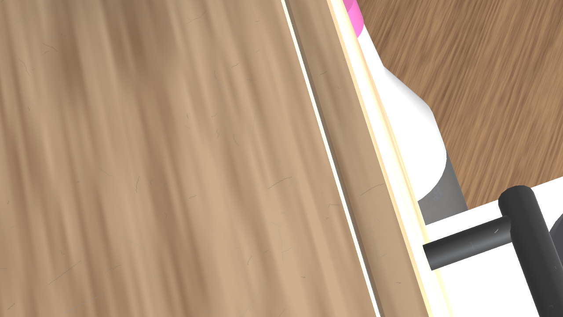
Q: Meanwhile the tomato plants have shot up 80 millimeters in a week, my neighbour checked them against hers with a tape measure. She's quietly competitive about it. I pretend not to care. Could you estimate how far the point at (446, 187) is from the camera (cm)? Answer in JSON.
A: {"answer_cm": 111.1}
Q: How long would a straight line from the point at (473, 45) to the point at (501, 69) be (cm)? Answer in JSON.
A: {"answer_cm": 2.8}
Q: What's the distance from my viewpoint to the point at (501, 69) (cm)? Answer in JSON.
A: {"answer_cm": 129.9}
